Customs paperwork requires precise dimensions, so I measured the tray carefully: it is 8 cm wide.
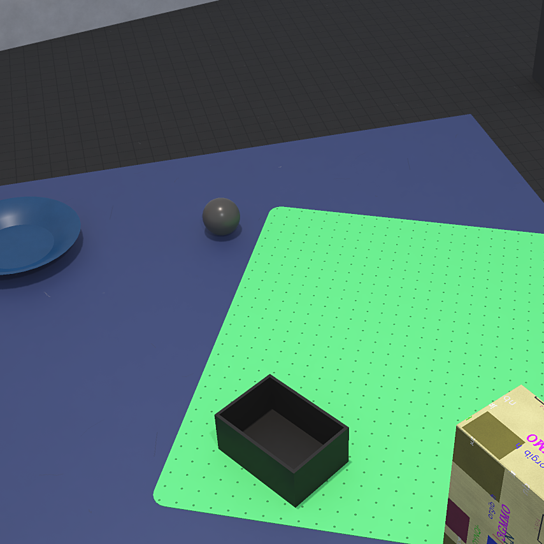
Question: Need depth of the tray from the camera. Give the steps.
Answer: Real size = 8.0 cm (from the question)
Endpoints: (234, 400), (332, 475)
Size in the image = sqrt((332 - 234)**2 + (475 - 400)**2) = 123 px
Focal length ~ 950 px
Depth = focal length * real size / size in the image = 950 * 8.0 / 123 = 61.8 cm
